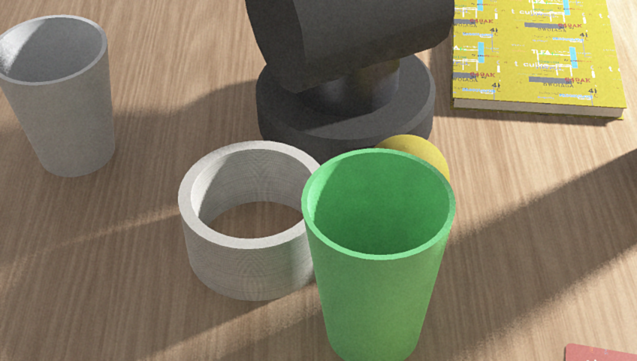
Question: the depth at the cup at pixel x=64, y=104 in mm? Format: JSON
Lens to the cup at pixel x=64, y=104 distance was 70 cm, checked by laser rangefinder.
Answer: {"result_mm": 700}

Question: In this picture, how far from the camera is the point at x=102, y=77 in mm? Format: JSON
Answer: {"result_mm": 715}

